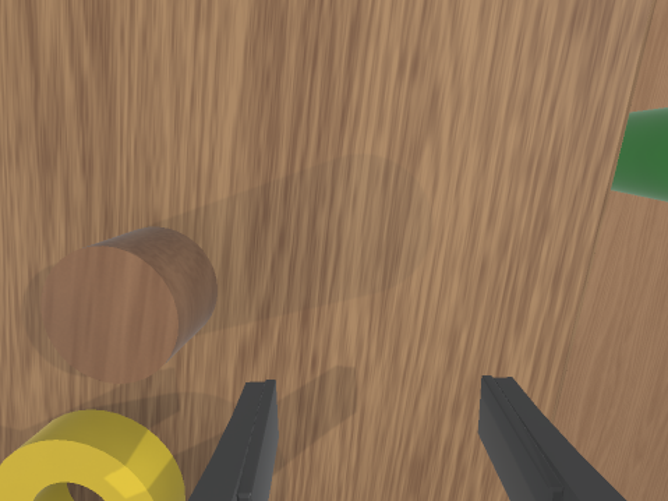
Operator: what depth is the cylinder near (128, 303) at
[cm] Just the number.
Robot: 13.4
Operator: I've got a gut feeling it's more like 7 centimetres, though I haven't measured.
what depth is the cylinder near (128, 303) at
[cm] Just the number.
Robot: 13.4
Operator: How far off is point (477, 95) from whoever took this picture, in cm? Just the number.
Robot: 14.2
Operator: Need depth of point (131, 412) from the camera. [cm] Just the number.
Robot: 17.8
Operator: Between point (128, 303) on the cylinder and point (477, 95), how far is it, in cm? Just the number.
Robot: 11.5
